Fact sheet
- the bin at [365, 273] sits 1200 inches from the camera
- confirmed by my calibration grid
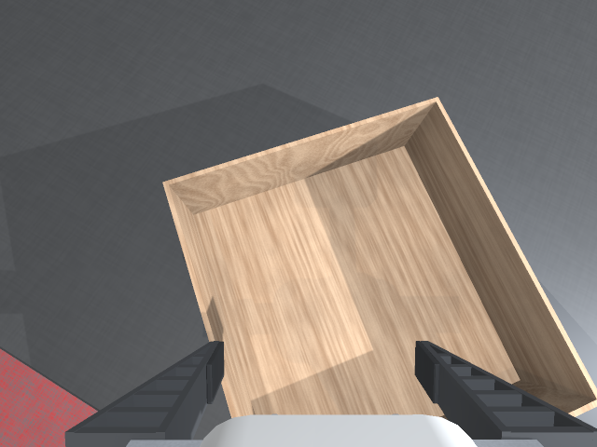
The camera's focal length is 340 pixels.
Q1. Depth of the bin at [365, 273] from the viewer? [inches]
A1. About 10.3 inches, going by the photo. Is 1200 inches a typo?

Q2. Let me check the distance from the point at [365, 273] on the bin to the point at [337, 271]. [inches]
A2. It comes to 0.8 inches.

